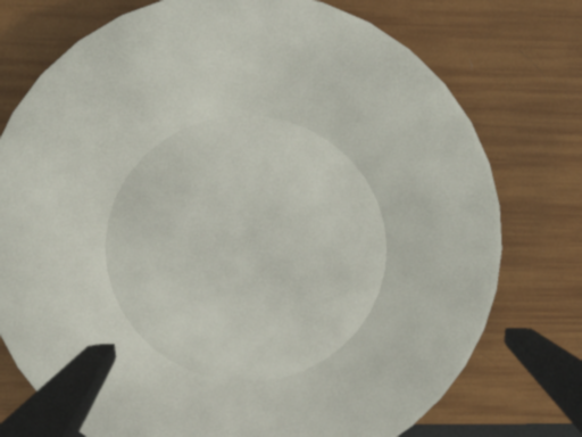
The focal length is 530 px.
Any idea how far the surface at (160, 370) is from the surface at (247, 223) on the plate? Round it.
9 centimetres

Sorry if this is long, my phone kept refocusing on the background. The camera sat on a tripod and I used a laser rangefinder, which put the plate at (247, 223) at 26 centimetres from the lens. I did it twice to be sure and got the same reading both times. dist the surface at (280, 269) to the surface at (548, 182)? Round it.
14 centimetres

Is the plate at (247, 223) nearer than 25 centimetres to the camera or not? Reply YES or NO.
NO

